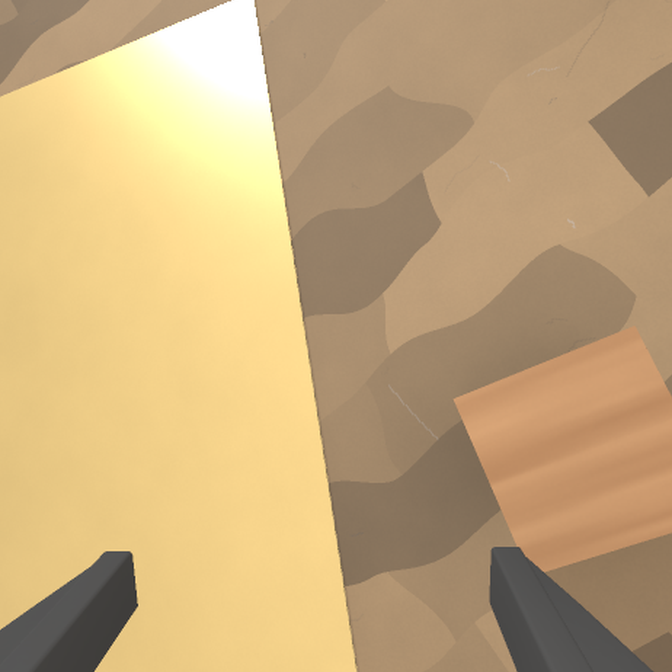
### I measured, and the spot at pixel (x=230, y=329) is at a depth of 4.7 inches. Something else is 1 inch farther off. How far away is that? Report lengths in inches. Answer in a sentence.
Going by the figure you gave, it's 5.7 inches.

